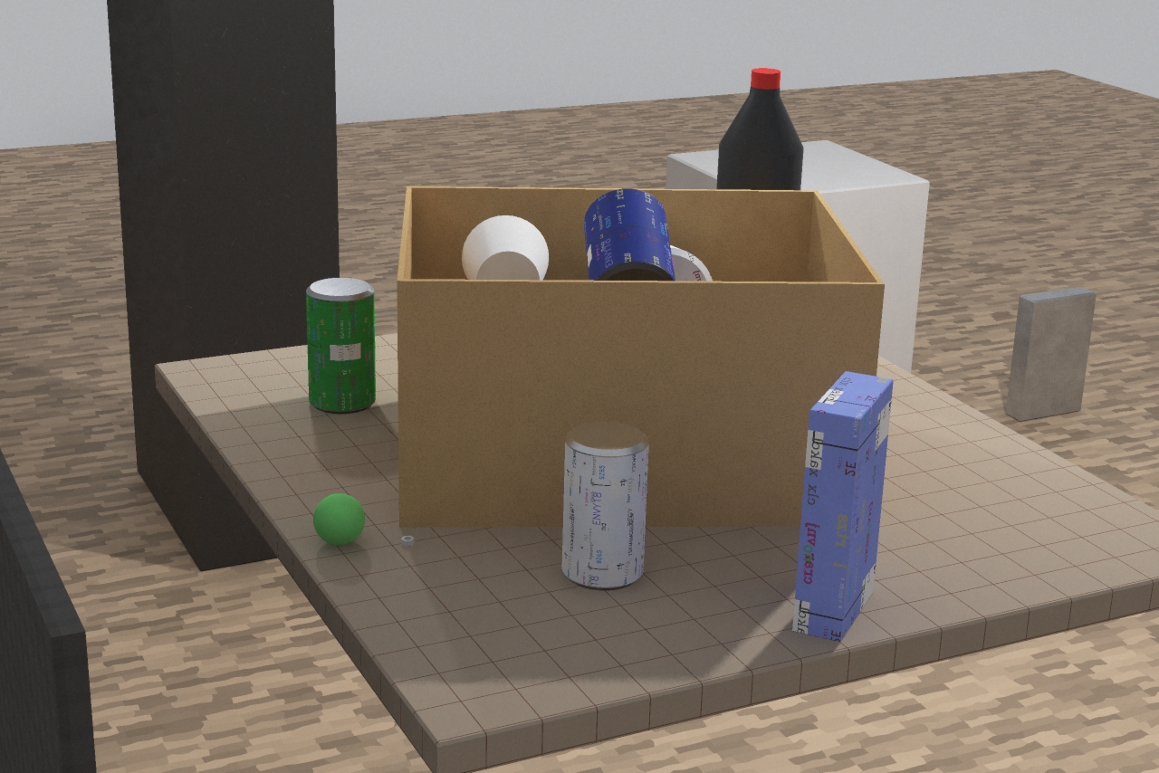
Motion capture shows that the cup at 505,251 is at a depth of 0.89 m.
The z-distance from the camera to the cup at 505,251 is 0.89 m.
